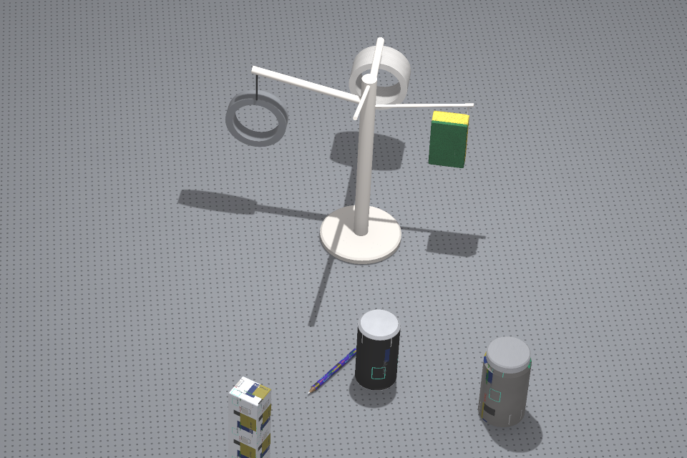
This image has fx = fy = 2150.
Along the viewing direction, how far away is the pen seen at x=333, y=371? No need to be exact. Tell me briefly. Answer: 3.4 m from the camera.
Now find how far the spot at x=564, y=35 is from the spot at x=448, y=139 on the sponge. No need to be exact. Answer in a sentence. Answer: They're about 0.7 m apart.
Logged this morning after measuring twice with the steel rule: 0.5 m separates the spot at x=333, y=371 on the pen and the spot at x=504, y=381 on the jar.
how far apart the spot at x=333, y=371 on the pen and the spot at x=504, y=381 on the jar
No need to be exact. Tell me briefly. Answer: 0.5 m, going by the figure you gave.
